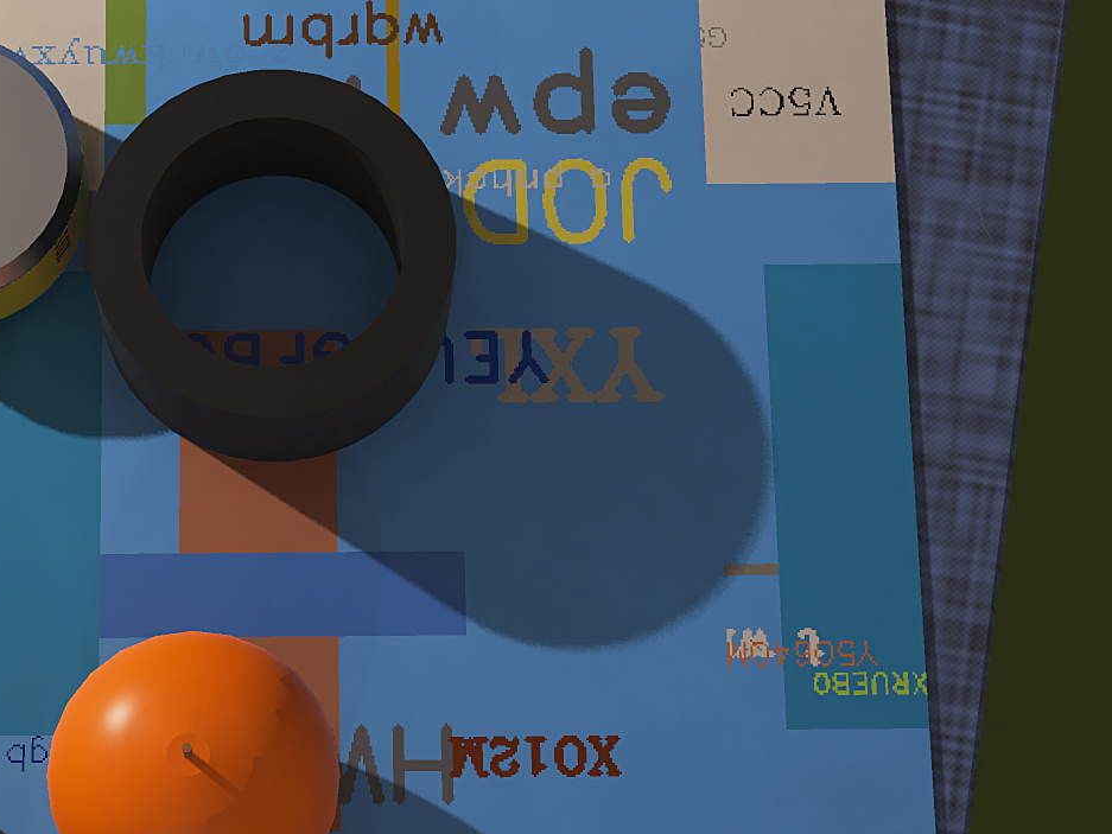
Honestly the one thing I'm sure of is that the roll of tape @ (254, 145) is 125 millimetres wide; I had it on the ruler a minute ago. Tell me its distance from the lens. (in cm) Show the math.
Real span ≈ 12.5 cm (your figure)
Endpoints: (90, 265), (453, 265)
Span in pixels = 453 − 90 = 363 px
Focal length ≈ 3080 px
Depth = focal length × real span / span in pixels = 3080 × 12.5 / 363 = 106.1 cm
